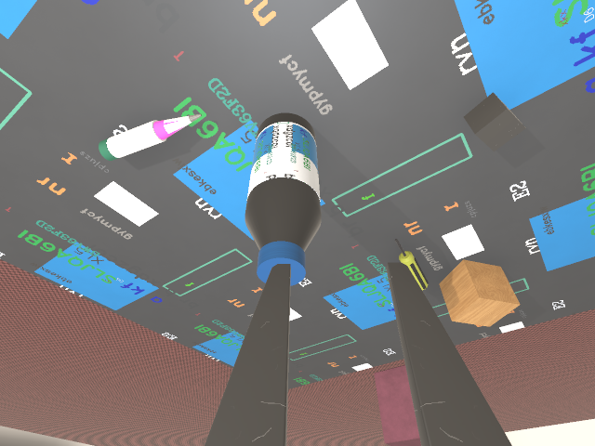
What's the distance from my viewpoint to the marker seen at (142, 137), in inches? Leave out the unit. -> 11.6
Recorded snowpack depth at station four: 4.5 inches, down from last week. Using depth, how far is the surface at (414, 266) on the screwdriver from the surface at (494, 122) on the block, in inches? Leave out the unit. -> 7.9
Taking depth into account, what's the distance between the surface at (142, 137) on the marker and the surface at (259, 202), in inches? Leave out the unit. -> 5.4
